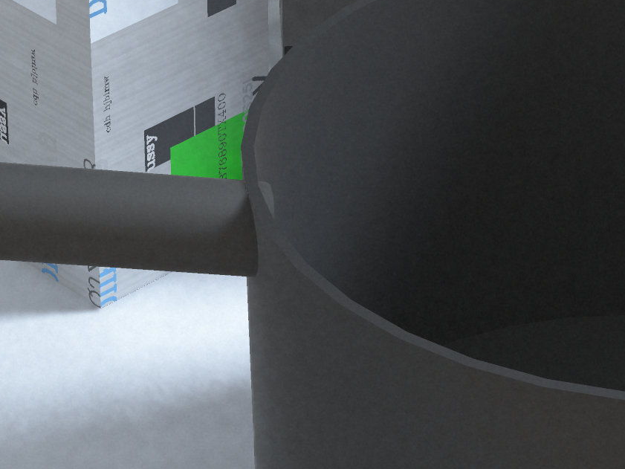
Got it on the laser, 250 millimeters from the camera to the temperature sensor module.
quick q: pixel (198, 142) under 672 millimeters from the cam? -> nope
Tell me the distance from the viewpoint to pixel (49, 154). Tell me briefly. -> Depth: 988 millimeters.
